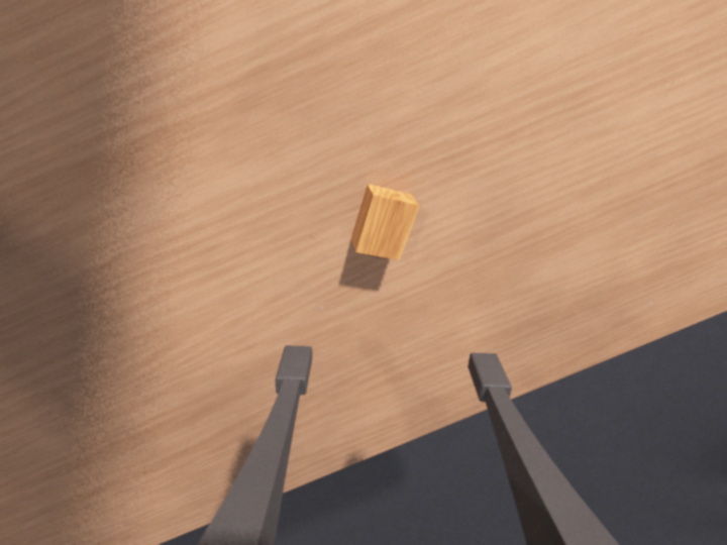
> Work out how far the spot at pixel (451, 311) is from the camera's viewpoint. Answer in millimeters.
256 mm
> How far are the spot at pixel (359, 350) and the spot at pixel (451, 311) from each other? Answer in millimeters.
60 mm
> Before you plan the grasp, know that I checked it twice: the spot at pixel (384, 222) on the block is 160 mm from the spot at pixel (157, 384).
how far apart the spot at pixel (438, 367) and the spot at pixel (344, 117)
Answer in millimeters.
167 mm
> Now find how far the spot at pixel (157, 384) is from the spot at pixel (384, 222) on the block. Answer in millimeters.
160 mm
